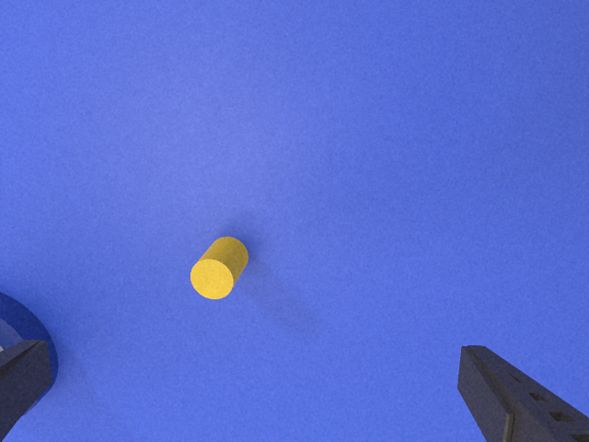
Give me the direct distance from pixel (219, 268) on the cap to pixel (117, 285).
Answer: 85 mm
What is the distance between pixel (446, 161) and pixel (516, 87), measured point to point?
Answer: 42 mm
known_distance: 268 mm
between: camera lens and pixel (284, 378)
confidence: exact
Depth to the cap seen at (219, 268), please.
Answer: 216 mm
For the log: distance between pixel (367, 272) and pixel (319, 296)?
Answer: 30 mm
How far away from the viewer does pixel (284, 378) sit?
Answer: 268 mm
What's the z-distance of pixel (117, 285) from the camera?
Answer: 264 mm
